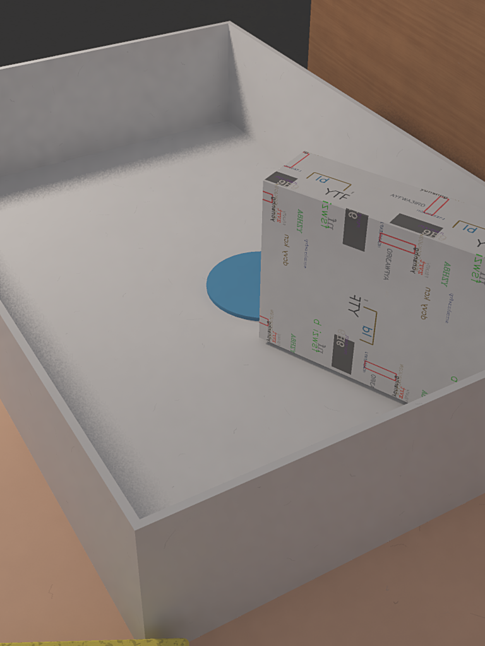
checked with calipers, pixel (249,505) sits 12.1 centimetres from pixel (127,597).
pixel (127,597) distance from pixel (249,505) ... 12.1 centimetres
